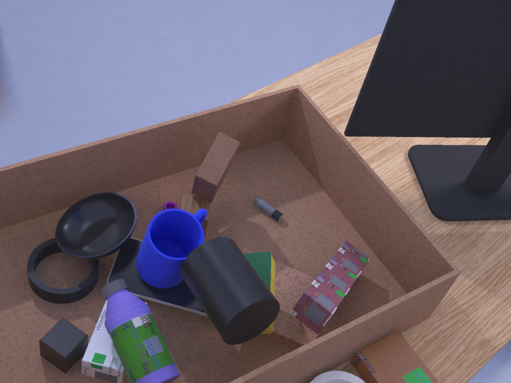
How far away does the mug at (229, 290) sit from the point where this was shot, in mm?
about 822 millimetres
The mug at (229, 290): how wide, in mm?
about 74 millimetres
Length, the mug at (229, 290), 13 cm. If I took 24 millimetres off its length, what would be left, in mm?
106 millimetres
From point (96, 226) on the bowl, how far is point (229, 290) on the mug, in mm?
about 288 millimetres
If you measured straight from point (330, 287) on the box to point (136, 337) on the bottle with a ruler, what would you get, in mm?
about 265 millimetres
